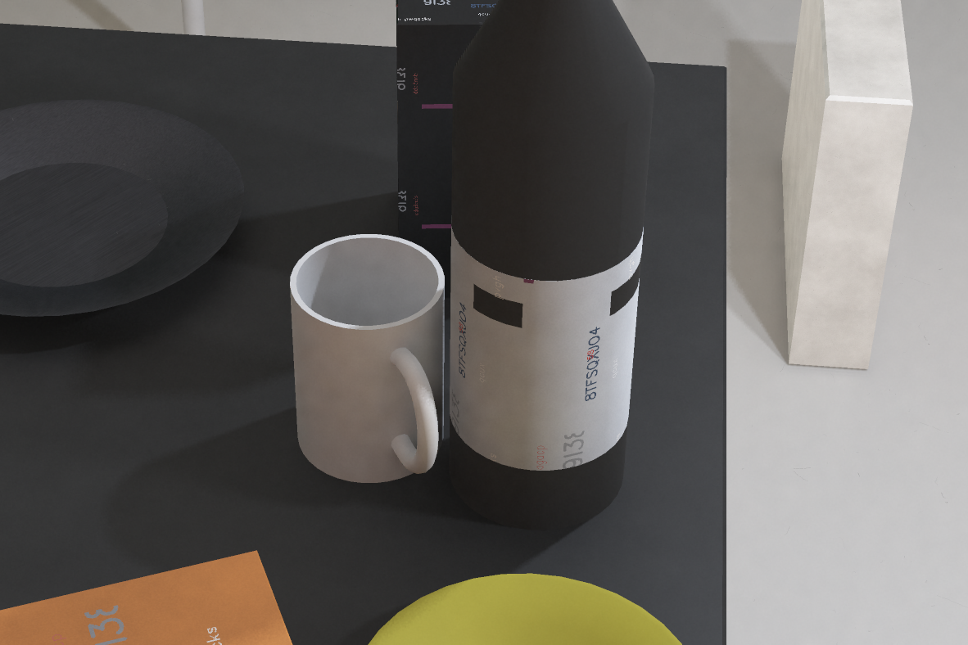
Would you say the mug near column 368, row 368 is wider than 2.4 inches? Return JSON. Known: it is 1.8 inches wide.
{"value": false}

